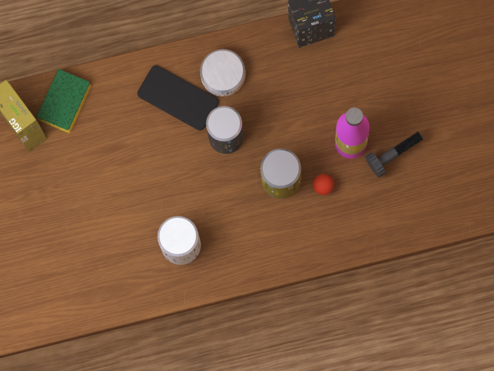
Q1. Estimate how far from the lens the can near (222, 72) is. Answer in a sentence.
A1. Seen from the camera, the can near (222, 72) lies at a depth of 3.89 m.

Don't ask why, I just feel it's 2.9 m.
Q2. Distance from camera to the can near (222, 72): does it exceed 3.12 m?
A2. yes

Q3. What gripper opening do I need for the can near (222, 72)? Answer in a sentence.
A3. Edge to edge, the can near (222, 72) spans 0.08 m.

